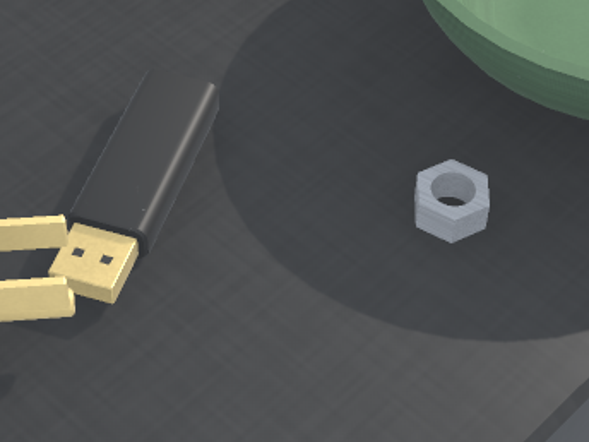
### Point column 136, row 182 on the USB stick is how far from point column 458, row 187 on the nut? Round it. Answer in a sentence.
The Euclidean distance from point column 458, row 187 on the nut to point column 136, row 182 on the USB stick measures 6cm.

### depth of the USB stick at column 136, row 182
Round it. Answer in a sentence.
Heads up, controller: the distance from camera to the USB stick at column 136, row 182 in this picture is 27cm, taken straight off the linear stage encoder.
The depth of the USB stick at column 136, row 182 is 27cm.

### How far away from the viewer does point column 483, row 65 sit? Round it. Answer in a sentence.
The depth of point column 483, row 65 is 28cm.

